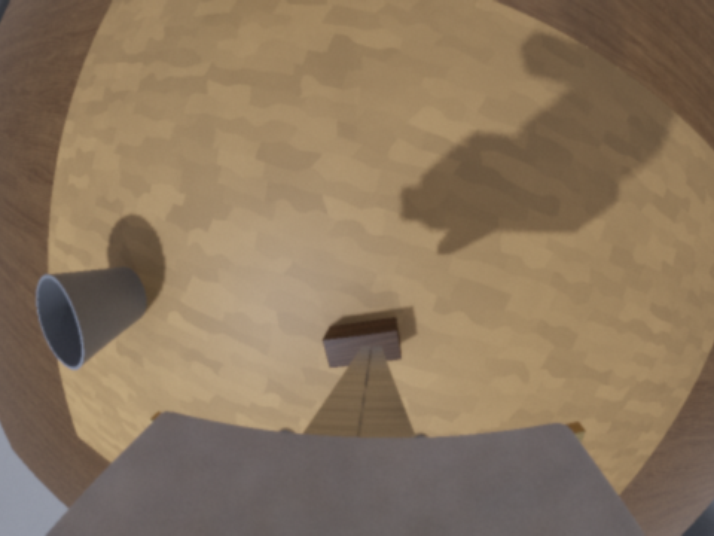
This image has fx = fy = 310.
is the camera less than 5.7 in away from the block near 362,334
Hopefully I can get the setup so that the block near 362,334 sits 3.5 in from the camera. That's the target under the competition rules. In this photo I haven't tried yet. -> No
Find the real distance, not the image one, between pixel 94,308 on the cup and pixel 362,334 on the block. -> About 9.2 in apart.
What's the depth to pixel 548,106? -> 8.2 in, roughly.
